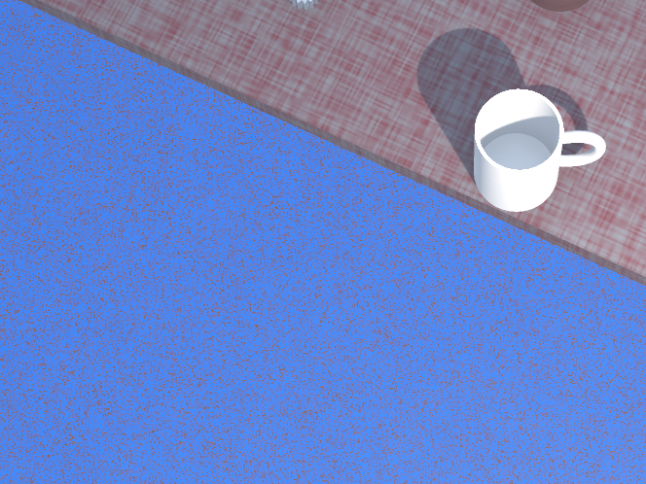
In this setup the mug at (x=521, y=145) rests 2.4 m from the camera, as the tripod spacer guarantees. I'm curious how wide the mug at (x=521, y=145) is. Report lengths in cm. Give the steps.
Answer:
Depth = 240.0 cm (your figure)
Edge pixels: (476, 182), (560, 116)
Size in pixels = √((560 - 476)² + (182 - 116)²) = 107 px
Focal length ≈ 2260 px
Actual size = depth · size in pixels / focal length = 240.0 · 107 / 2260 = 11.4 cm
